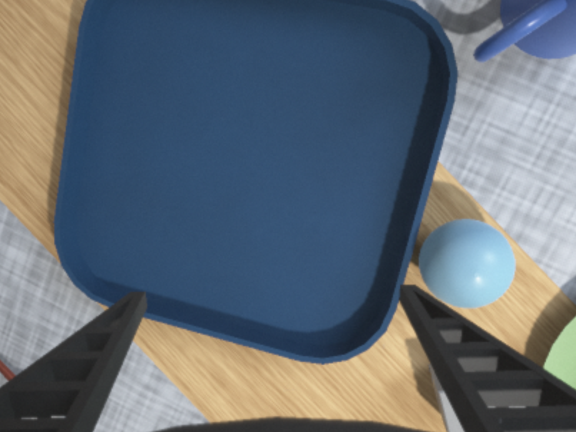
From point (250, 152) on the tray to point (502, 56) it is 18cm.
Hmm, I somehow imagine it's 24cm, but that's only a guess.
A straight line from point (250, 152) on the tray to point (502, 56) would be 18cm long.
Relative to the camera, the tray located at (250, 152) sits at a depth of 34cm.
